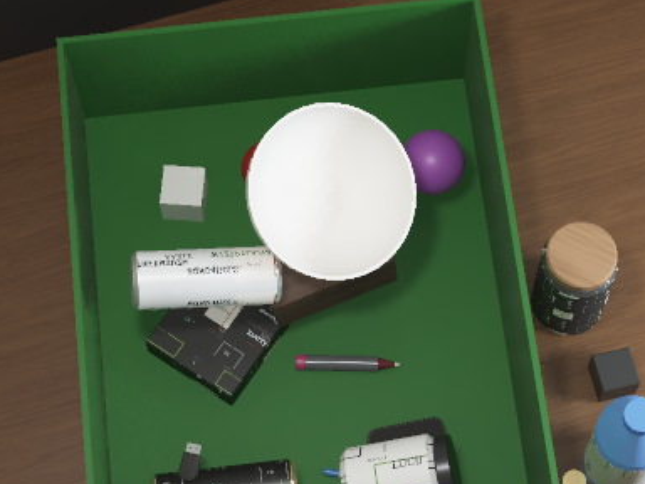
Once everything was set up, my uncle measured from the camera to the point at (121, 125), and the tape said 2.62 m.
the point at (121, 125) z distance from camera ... 2.62 m.
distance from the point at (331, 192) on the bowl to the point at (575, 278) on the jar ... 0.31 m.
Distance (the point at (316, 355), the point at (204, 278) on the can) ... 0.23 m.
